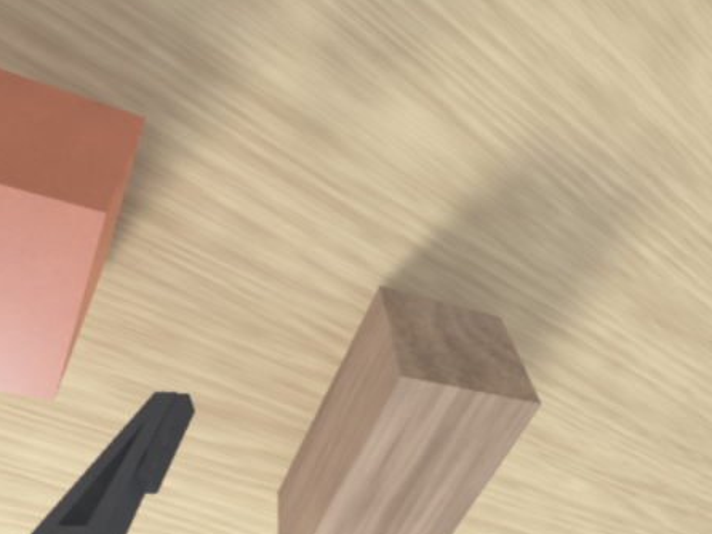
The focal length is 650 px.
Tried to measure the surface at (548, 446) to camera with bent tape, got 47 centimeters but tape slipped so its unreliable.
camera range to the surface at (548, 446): 21 centimeters
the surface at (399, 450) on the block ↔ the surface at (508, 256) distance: 6 centimeters
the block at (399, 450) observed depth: 15 centimeters
